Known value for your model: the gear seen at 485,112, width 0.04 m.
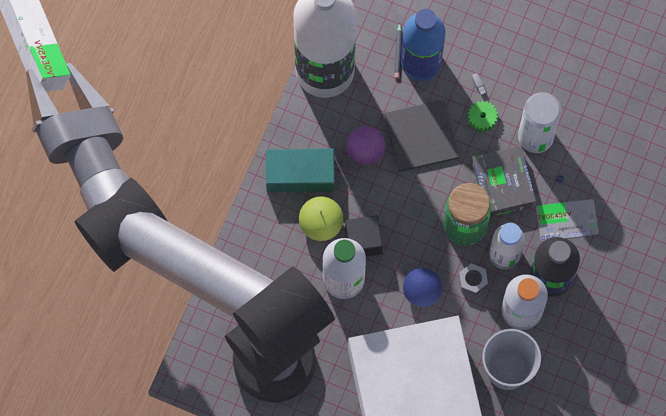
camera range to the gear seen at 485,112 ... 3.53 m.
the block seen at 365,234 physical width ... 0.04 m.
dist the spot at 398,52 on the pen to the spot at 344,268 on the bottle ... 0.36 m.
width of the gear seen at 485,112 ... 0.04 m.
